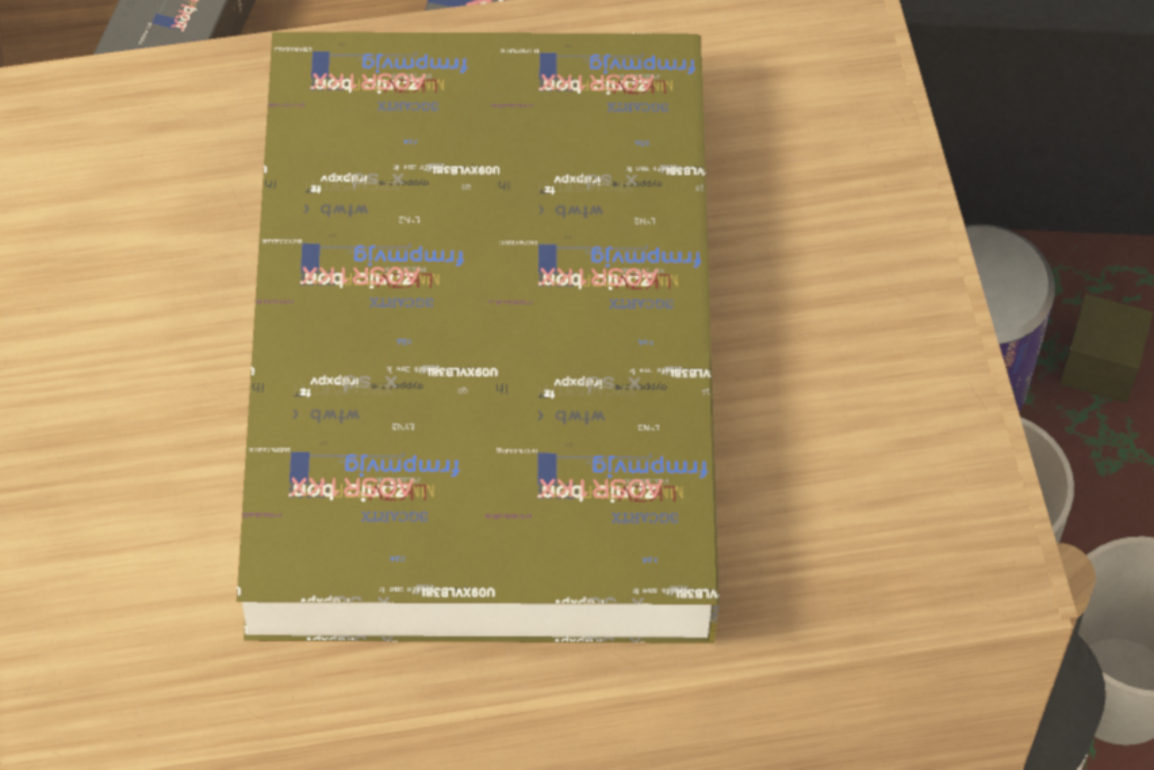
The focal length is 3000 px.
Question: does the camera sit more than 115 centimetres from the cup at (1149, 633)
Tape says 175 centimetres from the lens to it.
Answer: yes

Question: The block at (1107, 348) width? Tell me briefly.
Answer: The width of the block at (1107, 348) is 4 centimetres.

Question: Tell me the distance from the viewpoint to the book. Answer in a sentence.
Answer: Relative to the camera, the book sits at a depth of 124 centimetres.

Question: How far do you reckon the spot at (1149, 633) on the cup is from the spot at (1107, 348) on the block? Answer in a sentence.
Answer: A string stretched from the spot at (1149, 633) on the cup to the spot at (1107, 348) on the block would measure 18 centimetres.

